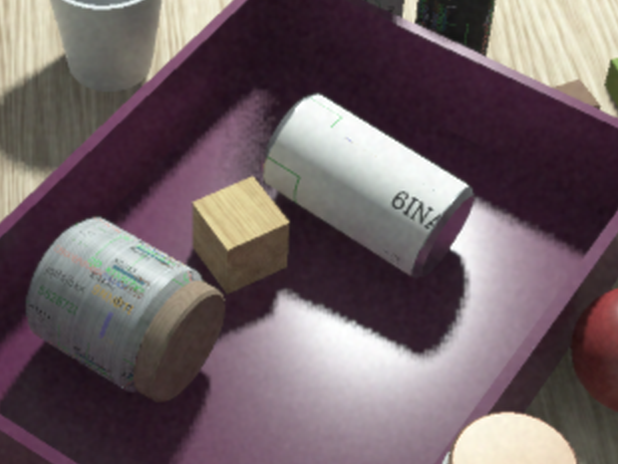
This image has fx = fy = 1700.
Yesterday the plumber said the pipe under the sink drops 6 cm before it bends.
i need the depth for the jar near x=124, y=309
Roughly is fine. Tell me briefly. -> The jar near x=124, y=309 is at a depth of 96 cm.
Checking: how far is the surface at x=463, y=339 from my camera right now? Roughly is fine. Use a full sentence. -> Measured from the camera, the surface at x=463, y=339 is 105 cm away.
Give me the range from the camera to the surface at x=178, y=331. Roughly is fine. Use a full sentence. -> The surface at x=178, y=331 has a depth from the camera of 96 cm.
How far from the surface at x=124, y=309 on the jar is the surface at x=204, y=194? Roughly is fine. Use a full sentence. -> Between the surface at x=124, y=309 on the jar and the surface at x=204, y=194, the distance is 17 cm.
